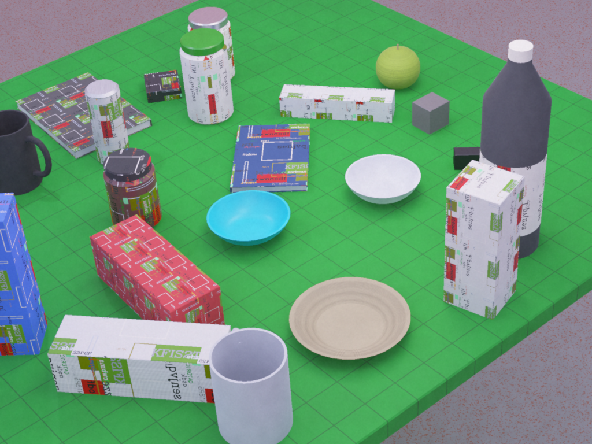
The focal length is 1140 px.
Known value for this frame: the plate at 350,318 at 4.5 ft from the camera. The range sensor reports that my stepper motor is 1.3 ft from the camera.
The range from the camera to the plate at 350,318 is 4.5 ft.
